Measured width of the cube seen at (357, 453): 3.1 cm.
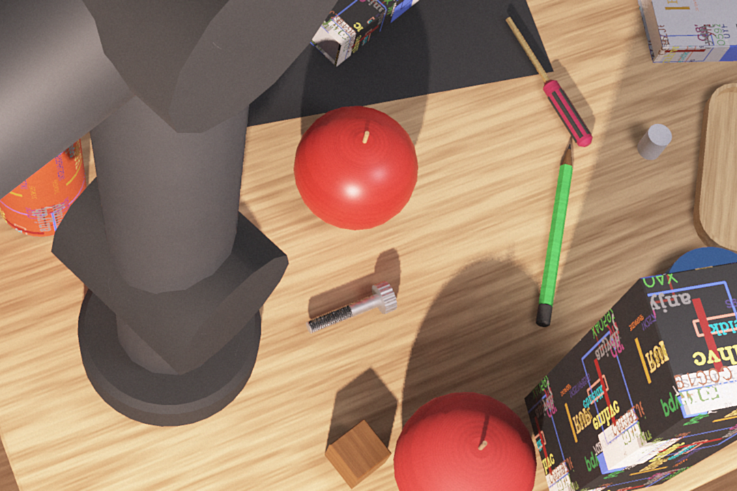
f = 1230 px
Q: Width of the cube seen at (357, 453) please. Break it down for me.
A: Actual size: about 3.1 cm, as given
Answer: 3.1 cm
